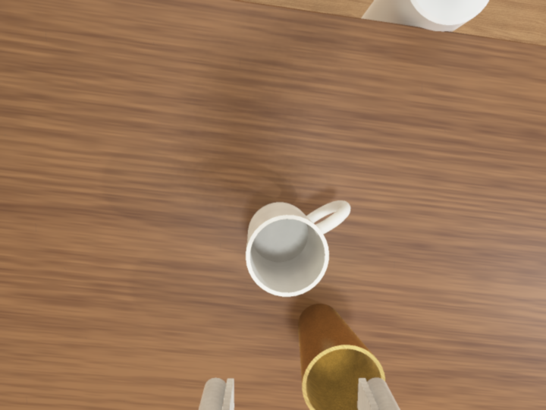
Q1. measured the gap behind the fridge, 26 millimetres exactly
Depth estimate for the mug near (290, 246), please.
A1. 389 millimetres

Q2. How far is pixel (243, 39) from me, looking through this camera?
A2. 367 millimetres

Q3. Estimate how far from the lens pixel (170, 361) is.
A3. 400 millimetres

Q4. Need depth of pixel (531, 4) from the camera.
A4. 1032 millimetres

